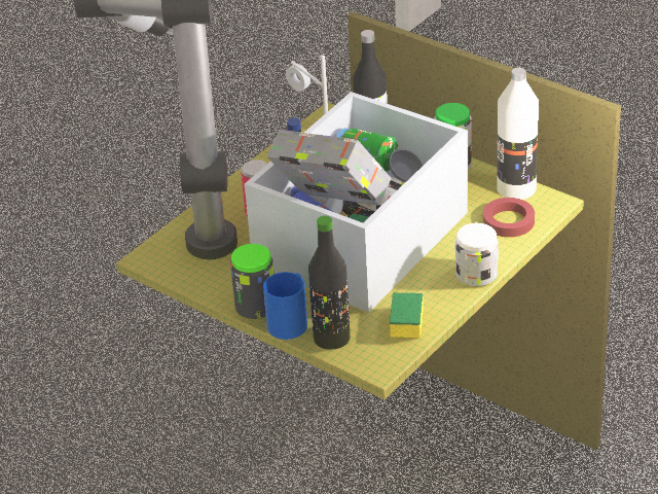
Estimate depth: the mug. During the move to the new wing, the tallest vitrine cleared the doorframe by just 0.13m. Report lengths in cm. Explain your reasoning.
Real span ≈ 8.1 cm
Endpoints: (266, 307), (305, 304)
Span in the image = sqrt((305 - 266)^2 + (307 - 304)^2) = 39 px
Focal length ≈ 1810 px
Distance = focal length * real span / span in the image = 1810 * 8.1 / 39 = 375.9 cm
